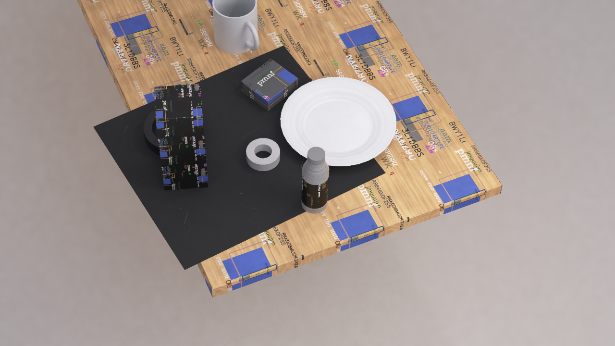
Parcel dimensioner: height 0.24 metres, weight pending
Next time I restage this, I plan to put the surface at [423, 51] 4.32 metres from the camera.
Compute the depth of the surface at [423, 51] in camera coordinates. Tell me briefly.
Somewhere near 3.2 metres.
